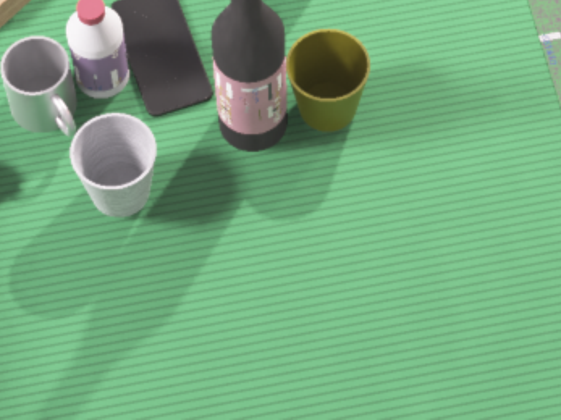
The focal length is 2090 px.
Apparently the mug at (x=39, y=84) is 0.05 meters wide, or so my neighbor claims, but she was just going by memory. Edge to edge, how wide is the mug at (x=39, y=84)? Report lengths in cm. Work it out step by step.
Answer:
Depth ~ 224.2 cm
Edge pixels: (7, 95), (72, 81)
Size in the image = sqrt((72 - 7)**2 + (95 - 81)**2) = 66 px
Physical size = depth * size in the image / focal length = 224.2 * 66 / 2090 = 7.1 cm
